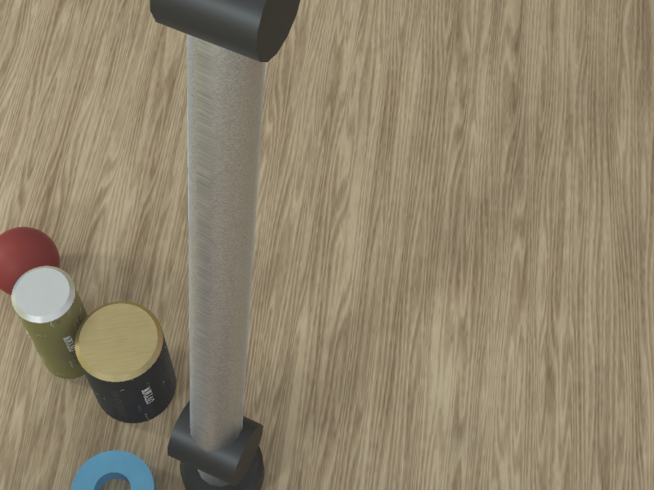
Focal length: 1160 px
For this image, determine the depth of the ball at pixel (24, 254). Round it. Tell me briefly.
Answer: Relative to the camera, the ball at pixel (24, 254) sits at a depth of 106 cm.
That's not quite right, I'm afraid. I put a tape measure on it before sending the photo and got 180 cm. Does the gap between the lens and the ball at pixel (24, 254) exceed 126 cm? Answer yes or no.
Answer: Yes.
